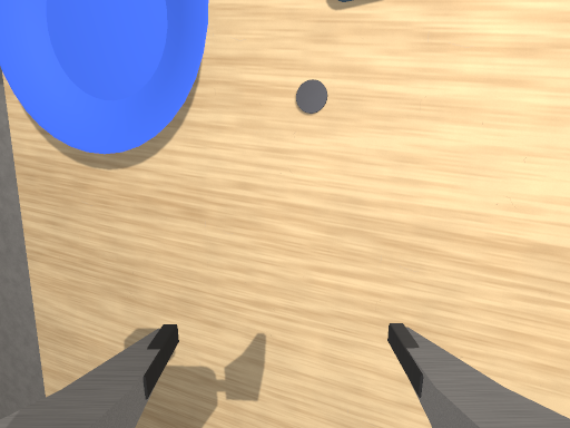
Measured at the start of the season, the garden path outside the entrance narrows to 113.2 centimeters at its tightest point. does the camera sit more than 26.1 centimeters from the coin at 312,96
No.

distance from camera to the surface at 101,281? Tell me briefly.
33.4 centimeters.

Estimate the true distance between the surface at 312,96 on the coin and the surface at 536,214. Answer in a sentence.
The distance is about 18.8 centimeters.

